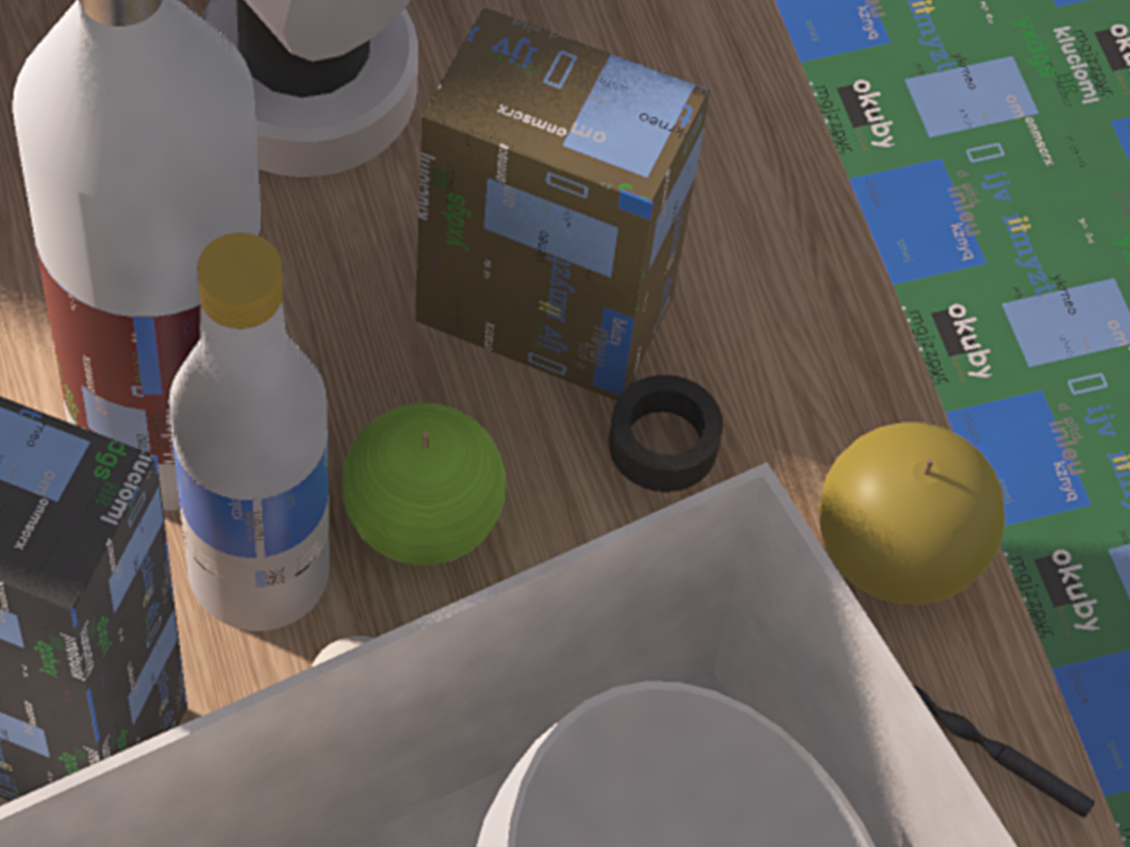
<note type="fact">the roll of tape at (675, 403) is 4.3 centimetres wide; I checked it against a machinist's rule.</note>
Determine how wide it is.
4.3 centimetres
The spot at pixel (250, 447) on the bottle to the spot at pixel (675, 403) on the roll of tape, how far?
22.8 centimetres
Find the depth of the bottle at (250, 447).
99.6 centimetres
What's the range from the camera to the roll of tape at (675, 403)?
115.2 centimetres
